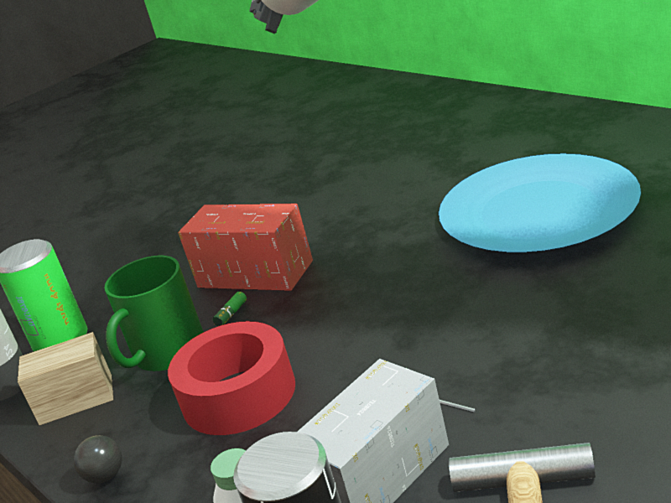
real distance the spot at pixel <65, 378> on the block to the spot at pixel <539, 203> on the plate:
571mm
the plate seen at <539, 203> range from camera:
1110mm
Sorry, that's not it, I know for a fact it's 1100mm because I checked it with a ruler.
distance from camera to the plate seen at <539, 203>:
1100mm
